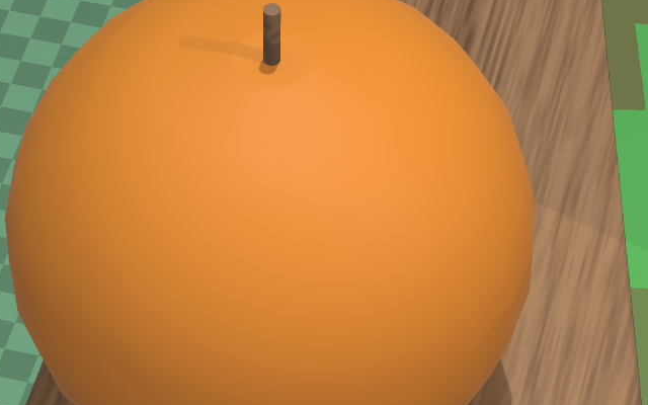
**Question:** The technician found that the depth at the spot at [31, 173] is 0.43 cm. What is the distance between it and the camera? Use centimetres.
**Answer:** I think there's been a mix-up: it looks like 46.9 cm, not 0.43 cm.

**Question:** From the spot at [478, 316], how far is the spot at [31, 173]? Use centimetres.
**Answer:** 6.9 cm.

